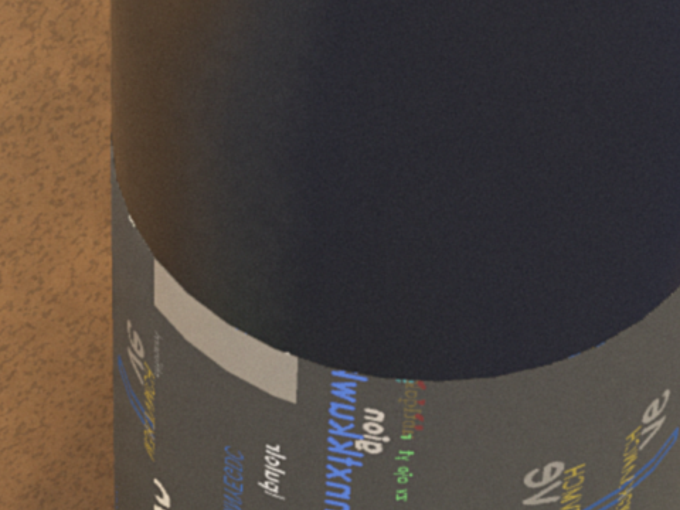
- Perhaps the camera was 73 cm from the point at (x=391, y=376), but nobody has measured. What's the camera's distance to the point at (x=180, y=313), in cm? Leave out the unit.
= 55.3
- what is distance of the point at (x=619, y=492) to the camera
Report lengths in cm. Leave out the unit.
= 57.5
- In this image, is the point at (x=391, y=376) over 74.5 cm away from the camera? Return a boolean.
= False
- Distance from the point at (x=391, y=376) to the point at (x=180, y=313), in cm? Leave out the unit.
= 2.9
